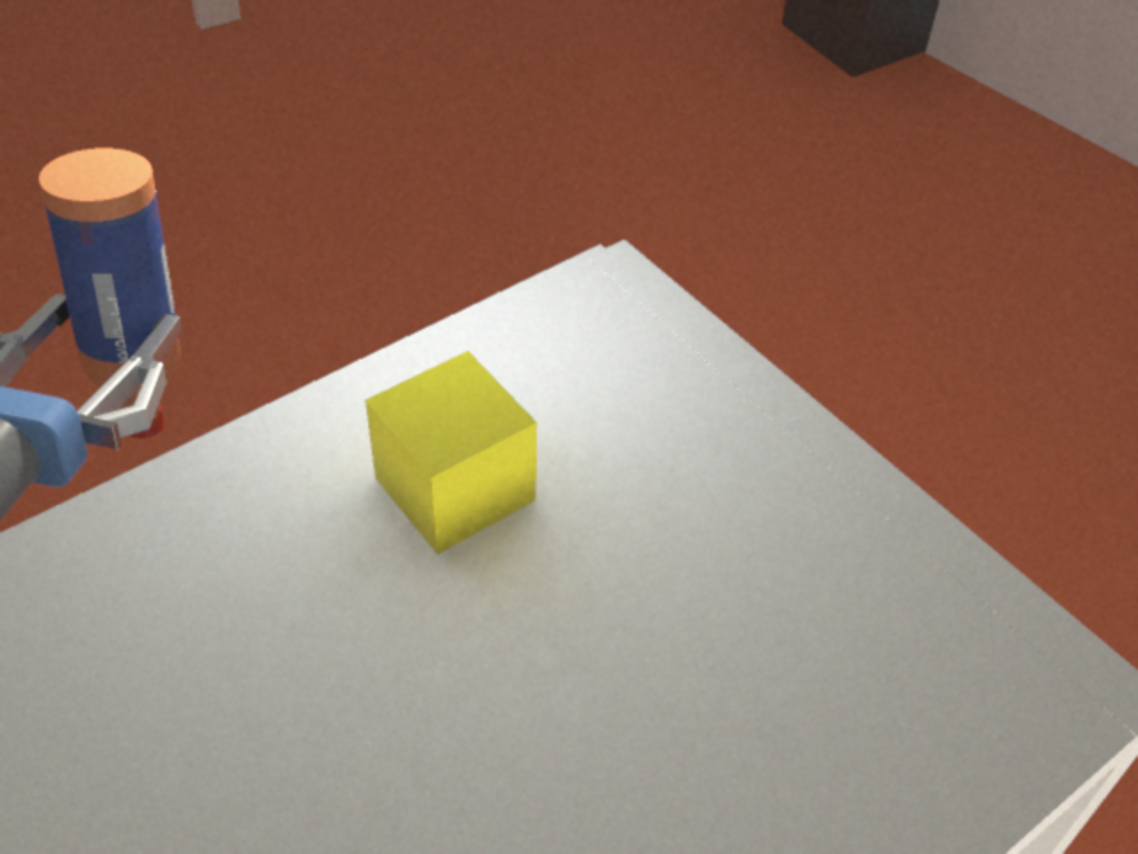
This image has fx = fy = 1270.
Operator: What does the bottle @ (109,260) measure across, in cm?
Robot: 6.8 centimetres wide.
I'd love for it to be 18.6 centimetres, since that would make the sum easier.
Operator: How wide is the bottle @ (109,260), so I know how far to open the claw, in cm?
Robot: Looks like 6.8 centimetres.
